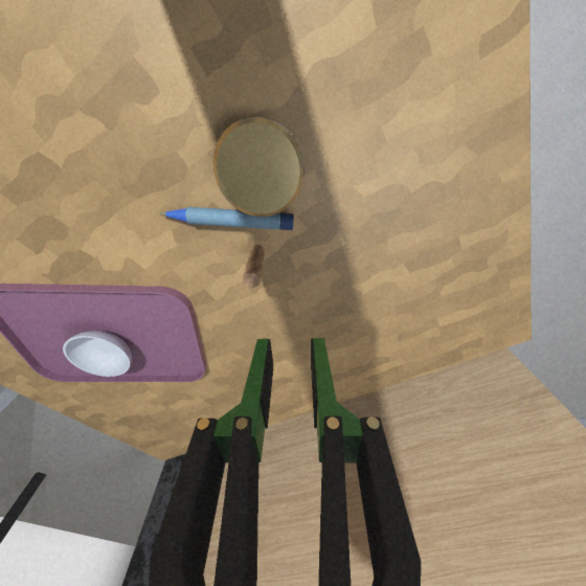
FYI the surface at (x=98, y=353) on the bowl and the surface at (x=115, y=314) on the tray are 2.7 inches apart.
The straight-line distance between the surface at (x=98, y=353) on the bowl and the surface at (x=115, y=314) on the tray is 2.7 inches.
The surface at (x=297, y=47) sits 6.1 inches from the camera.
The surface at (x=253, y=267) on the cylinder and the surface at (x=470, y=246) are 8.1 inches apart.
